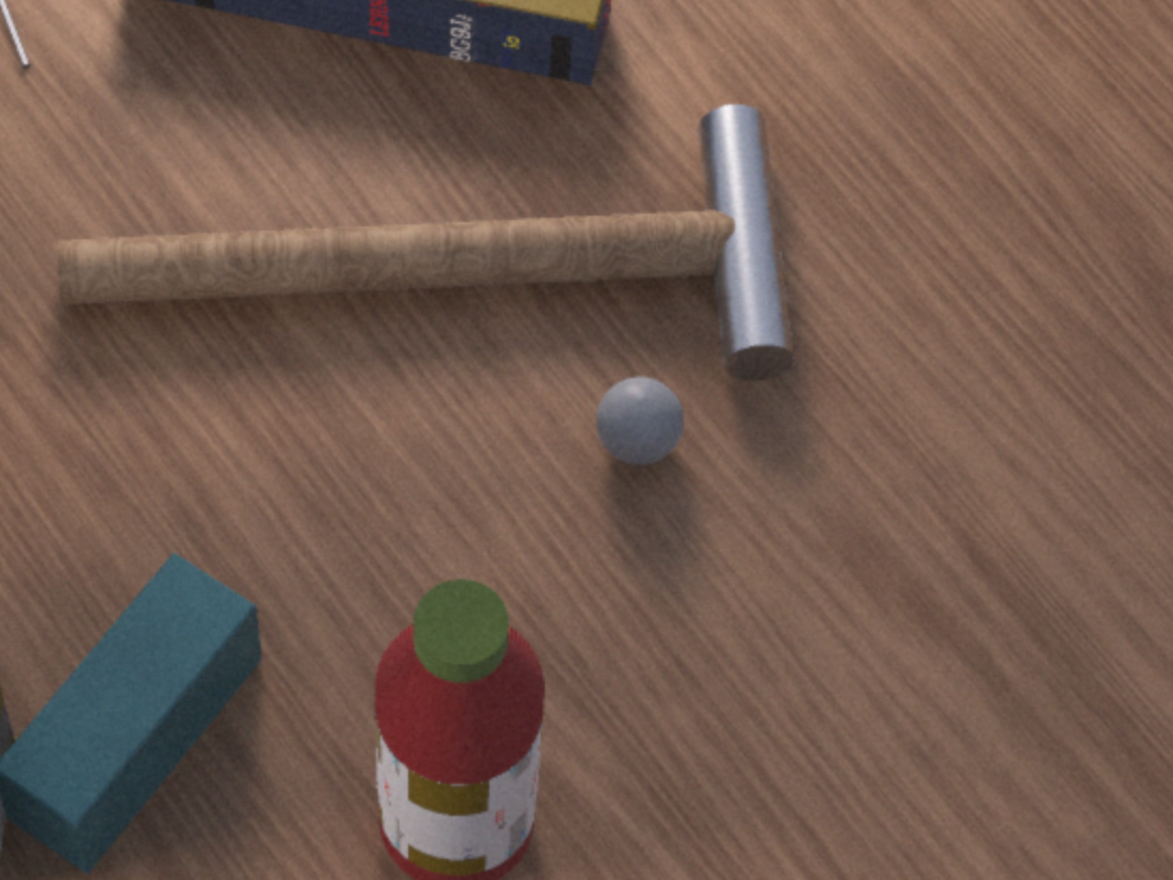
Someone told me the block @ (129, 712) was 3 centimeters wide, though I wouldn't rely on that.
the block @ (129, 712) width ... 5 centimeters
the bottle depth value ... 102 centimeters
